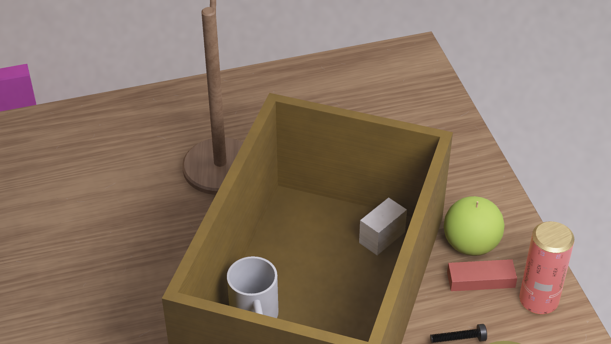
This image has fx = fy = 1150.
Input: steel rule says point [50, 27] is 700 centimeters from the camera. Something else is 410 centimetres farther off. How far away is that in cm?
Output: 1110 centimetres
